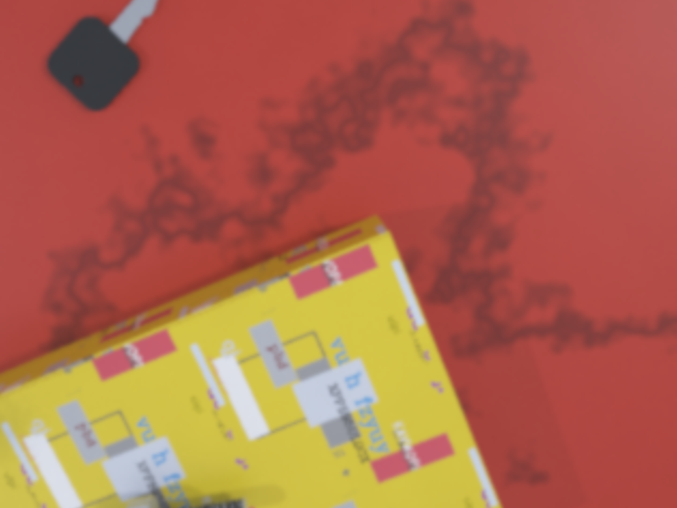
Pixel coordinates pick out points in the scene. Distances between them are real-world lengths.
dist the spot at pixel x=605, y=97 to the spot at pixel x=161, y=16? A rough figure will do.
15 cm
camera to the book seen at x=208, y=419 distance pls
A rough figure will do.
27 cm
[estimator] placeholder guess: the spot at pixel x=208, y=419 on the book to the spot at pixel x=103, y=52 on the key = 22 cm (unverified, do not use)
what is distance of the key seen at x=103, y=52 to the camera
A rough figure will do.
27 cm
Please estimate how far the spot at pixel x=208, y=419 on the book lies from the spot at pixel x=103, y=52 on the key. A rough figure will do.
13 cm
